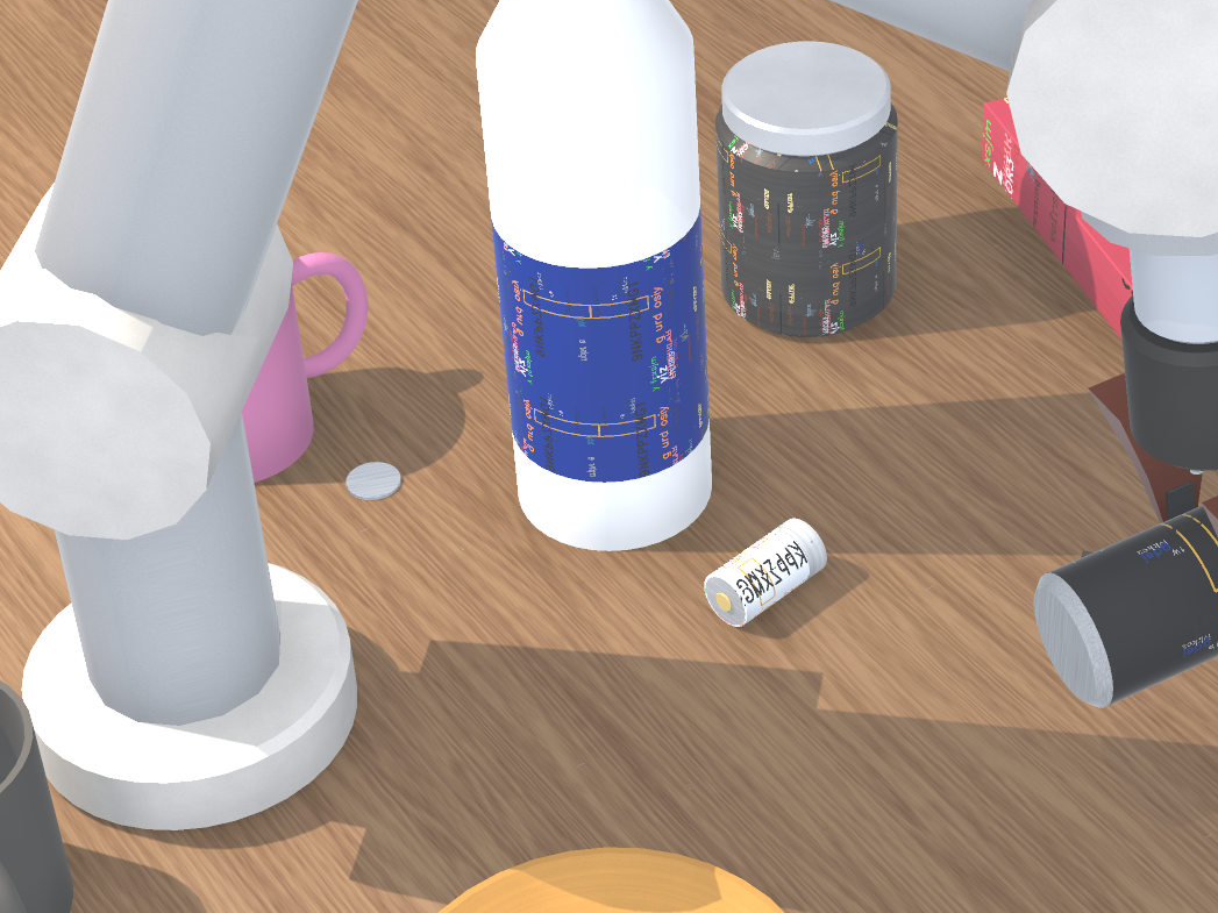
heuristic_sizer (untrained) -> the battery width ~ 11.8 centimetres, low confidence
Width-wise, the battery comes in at 2.5 centimetres.
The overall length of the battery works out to 5.6 centimetres.
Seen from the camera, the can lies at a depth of 106.1 centimetres.
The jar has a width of 8.3 centimetres.
